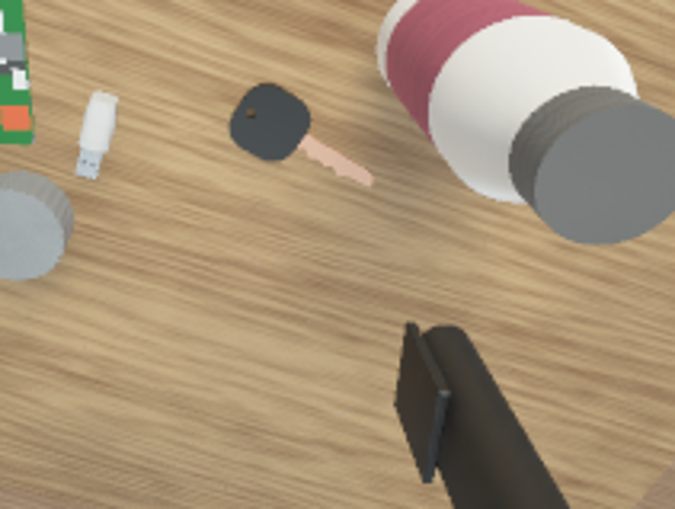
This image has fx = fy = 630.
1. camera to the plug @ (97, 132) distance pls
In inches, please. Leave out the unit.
8.4
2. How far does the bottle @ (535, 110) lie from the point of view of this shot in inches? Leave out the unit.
5.5
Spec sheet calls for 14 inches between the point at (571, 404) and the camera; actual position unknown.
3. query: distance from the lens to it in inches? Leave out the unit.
13
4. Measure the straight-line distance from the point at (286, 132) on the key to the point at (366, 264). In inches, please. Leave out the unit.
2.7
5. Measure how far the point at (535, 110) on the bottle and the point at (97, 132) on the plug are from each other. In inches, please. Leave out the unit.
5.8
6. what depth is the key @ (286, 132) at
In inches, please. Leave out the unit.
9.2
